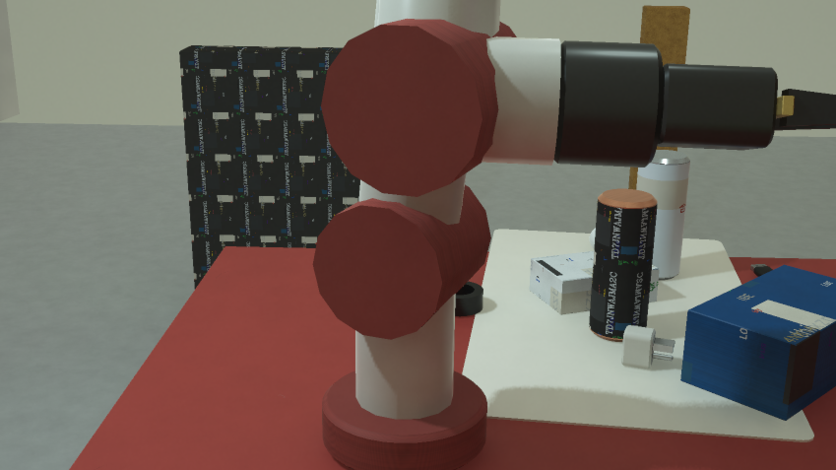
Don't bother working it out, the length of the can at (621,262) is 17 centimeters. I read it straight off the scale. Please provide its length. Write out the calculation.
Real size ≈ 17.0 cm, as given
There's nothing to calculate: the length is 17.0 cm.
